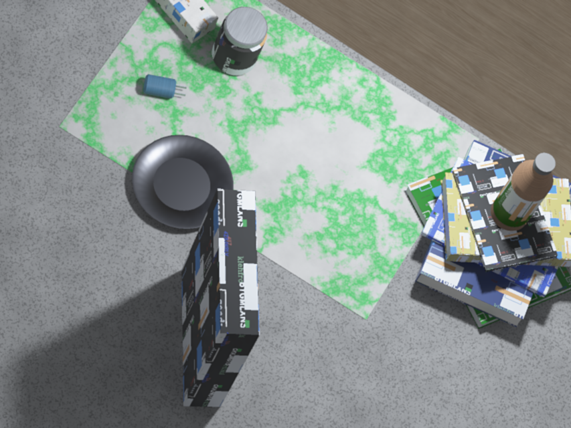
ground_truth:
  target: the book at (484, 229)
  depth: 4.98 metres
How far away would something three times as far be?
14.94 metres.
